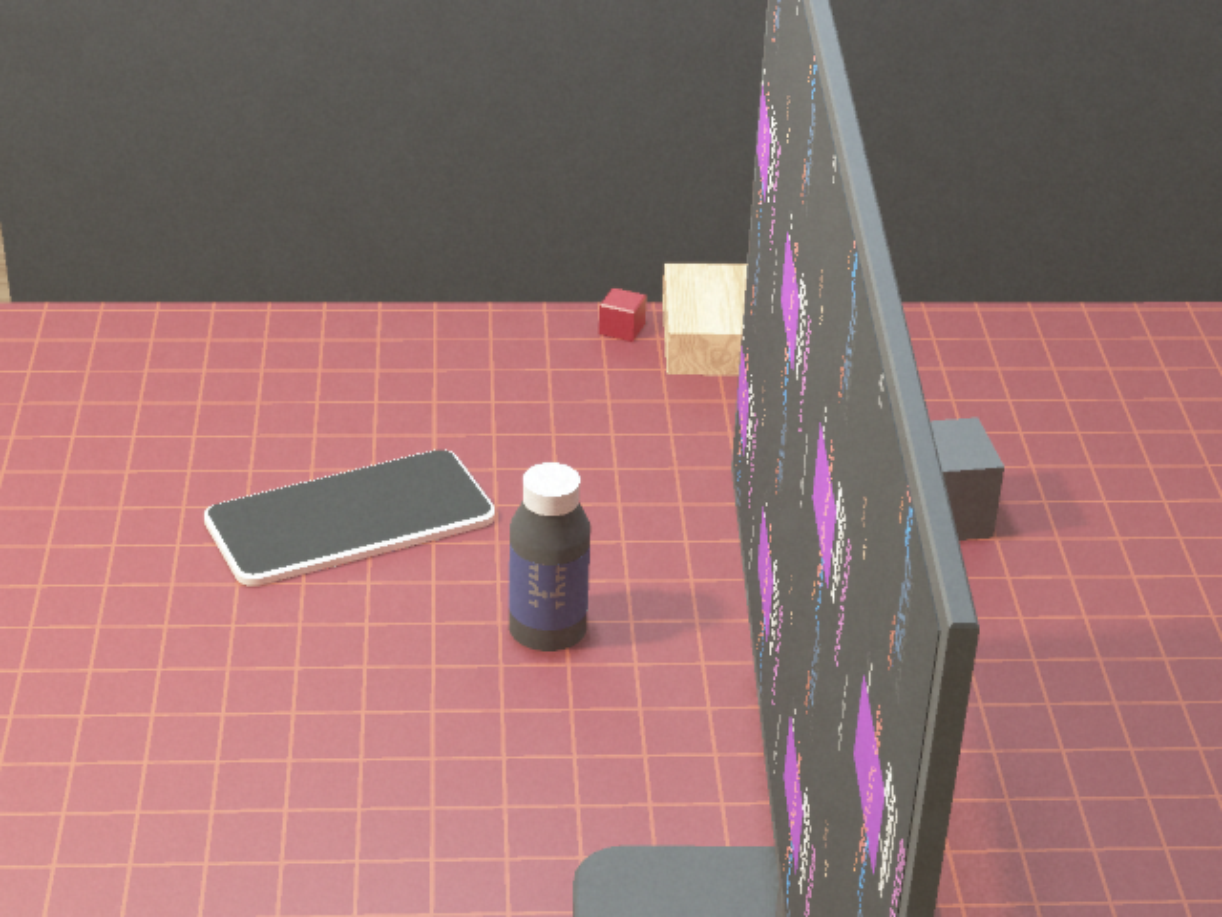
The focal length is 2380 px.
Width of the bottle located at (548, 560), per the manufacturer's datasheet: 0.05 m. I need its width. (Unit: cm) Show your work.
Real span = 5.0 cm (your figure)
No estimate is needed, so the answer is 5.0 cm.
